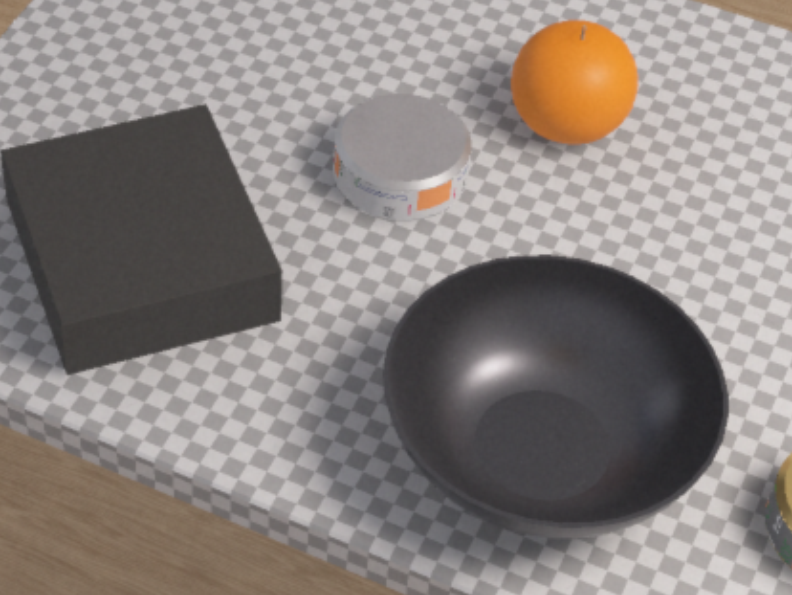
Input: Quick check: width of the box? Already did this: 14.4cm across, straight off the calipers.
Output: 14.4cm
